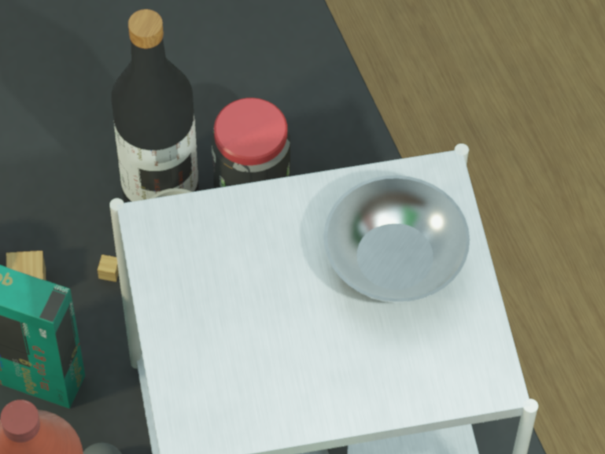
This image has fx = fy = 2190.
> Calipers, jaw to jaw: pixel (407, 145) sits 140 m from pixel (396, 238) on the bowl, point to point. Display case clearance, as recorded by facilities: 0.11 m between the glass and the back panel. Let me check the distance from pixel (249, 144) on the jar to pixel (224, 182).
0.06 m
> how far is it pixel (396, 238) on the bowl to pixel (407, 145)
I think there's been a mix-up: it looks like 1.15 m, not 140 m.
